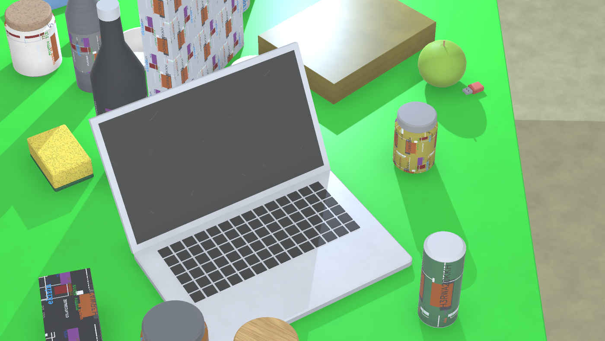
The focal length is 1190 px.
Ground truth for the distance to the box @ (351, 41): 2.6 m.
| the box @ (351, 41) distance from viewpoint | 2.6 m |
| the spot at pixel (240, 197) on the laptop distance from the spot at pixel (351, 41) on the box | 0.5 m |
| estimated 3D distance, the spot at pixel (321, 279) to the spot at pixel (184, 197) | 0.3 m |
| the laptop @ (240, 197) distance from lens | 2.3 m |
